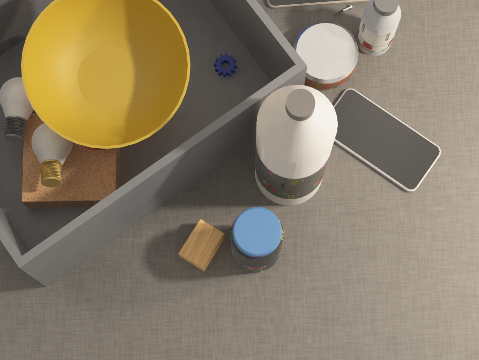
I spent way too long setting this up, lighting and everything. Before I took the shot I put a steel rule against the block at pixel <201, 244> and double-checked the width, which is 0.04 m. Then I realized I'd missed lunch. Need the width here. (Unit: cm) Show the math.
Physical size ≈ 4.0 cm (given)
So the width is 4.0 cm.
